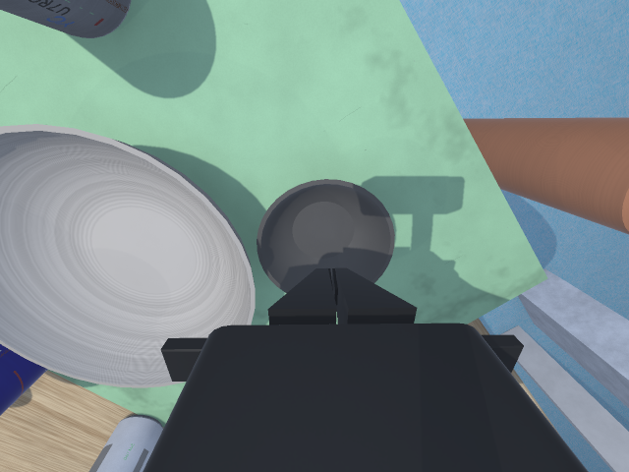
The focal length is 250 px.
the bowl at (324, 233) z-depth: 203 millimeters
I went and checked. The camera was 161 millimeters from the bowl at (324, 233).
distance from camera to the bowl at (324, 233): 161 millimeters
